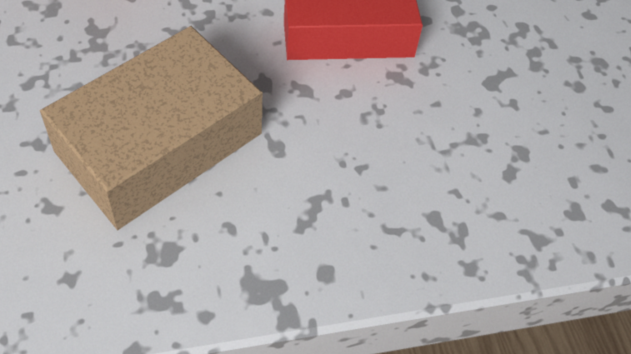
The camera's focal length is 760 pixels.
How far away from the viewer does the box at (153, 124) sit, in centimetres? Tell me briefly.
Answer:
Maybe 25.4 centimetres.
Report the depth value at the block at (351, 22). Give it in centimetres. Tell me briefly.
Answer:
29.7 centimetres, roughly.
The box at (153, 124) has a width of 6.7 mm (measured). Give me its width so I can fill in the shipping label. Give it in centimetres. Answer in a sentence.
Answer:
About 6.7 centimetres, going by the photo. Is 6.7 mm a typo?
